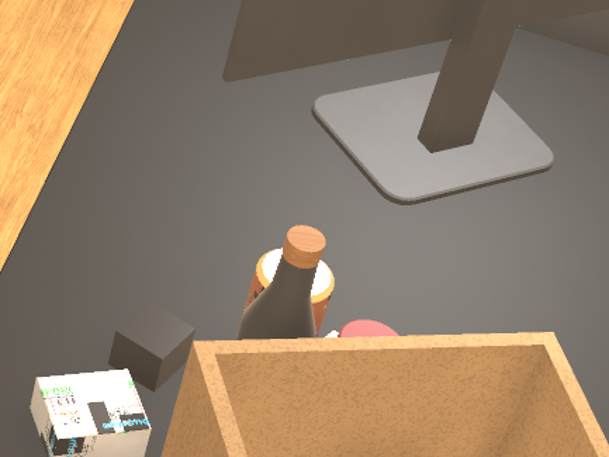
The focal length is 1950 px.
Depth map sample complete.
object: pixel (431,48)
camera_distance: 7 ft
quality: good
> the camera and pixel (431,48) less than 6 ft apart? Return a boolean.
False
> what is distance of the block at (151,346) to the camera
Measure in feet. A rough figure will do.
5
